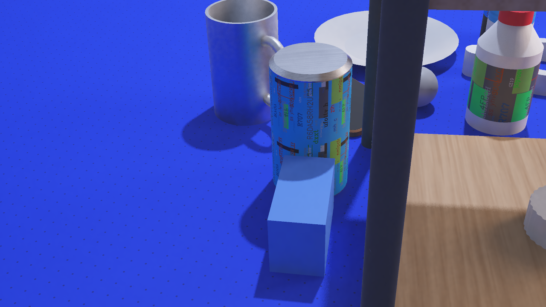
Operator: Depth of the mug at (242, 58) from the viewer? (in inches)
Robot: 24 inches.
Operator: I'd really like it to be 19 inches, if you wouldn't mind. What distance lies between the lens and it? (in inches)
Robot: 24 inches.
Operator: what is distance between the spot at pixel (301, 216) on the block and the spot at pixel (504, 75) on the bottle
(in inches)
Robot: 10 inches.
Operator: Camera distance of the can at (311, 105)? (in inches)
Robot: 19 inches.
